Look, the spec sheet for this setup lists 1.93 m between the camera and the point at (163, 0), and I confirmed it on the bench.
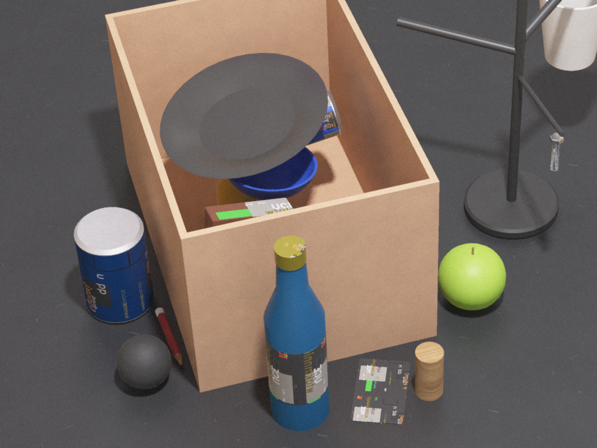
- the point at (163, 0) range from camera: 1.93 m
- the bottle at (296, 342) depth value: 1.39 m
